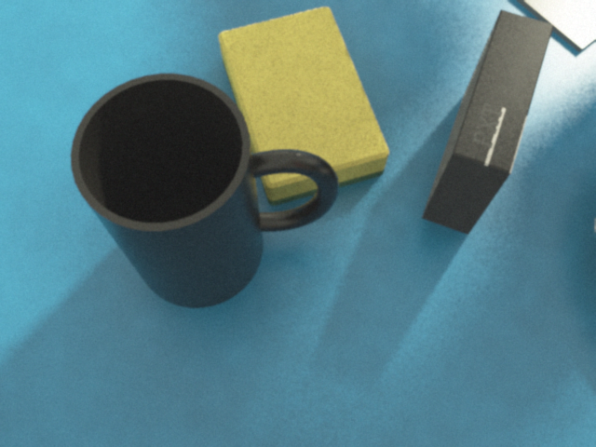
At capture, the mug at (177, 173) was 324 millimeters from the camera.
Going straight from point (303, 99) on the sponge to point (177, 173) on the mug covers 78 millimeters.
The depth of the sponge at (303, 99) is 343 millimeters.
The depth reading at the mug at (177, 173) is 324 millimeters.
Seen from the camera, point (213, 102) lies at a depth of 257 millimeters.
